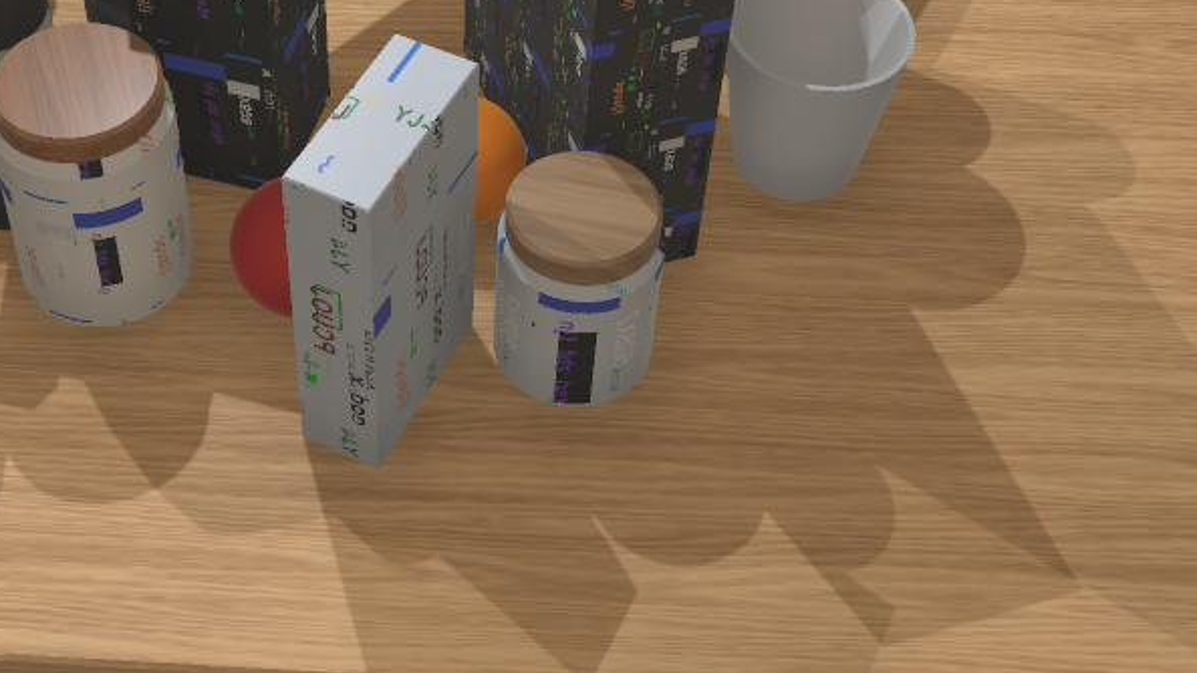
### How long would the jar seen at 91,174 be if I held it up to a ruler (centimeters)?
My estimate is 13.8 cm.

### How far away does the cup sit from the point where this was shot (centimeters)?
I'd say 93.8 cm.

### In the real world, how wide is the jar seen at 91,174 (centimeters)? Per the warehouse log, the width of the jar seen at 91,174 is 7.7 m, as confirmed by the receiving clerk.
I think there's been a mix-up: it looks like 7.7 cm, not 7.7 m.

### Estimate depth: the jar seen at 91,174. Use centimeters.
Close to 79.9 cm.

